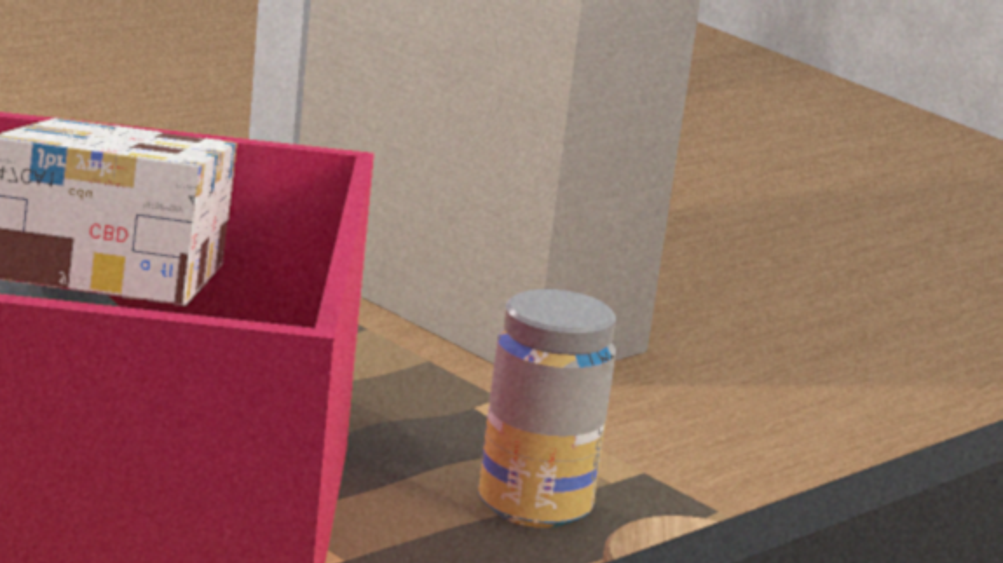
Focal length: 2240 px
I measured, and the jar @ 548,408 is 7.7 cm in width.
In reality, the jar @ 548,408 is 7.7 cm wide.
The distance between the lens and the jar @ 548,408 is 145.8 cm.
